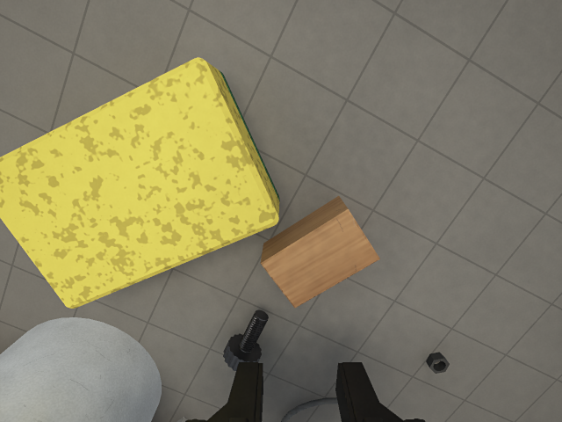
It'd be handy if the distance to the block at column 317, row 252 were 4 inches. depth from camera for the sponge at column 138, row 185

5 inches.

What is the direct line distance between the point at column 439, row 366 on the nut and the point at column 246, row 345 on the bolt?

4 inches.

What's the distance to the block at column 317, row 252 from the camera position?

5 inches.

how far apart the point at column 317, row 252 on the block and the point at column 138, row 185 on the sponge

3 inches.

